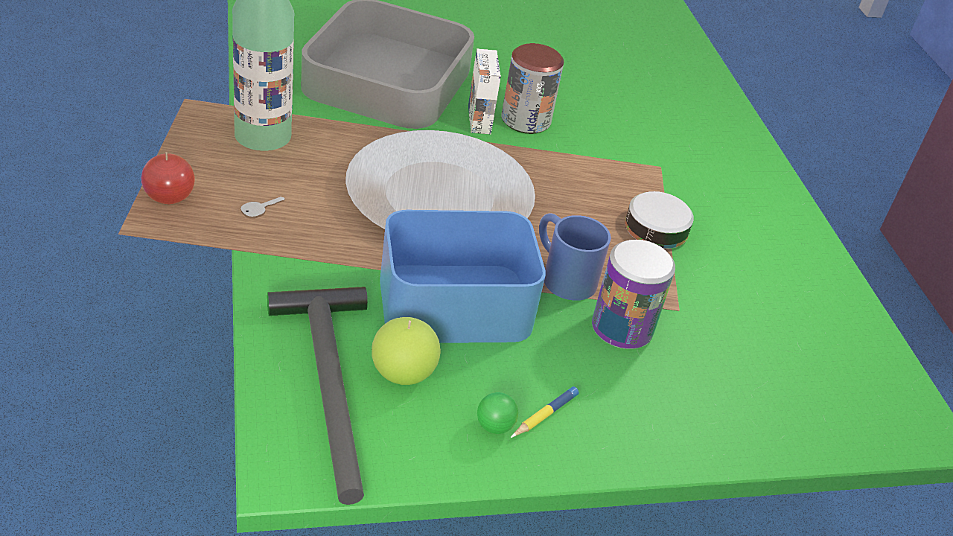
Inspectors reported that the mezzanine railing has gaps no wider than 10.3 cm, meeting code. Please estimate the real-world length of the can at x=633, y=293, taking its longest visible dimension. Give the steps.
Distance from the camera ≈ 122.7 cm
Edge pixels: (614, 346), (649, 242)
Apparent span = √((649 − 614)² + (346 − 242)²) = 110 px
Focal length ≈ 1080 px
Physical span = distance from the camera × apparent span ÷ focal length = 122.7 × 110 ÷ 1080 = 12.5 cm
